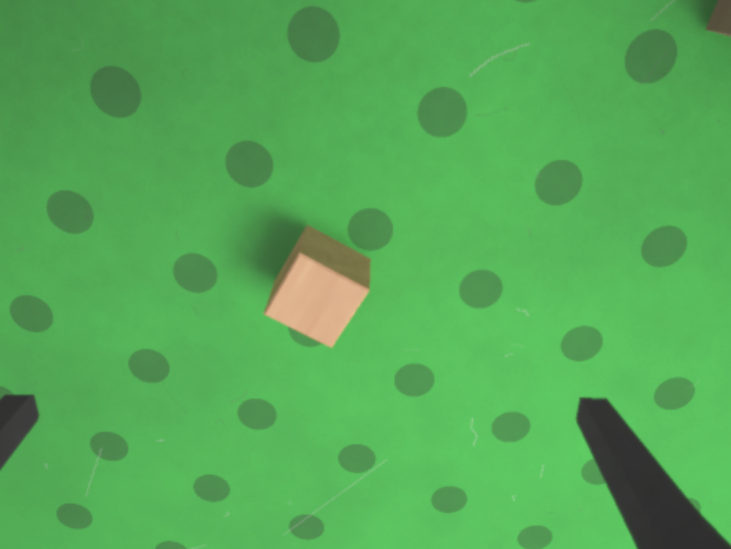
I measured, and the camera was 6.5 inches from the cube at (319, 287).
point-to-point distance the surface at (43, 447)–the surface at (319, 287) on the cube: 5 inches.
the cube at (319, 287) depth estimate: 6.5 inches.
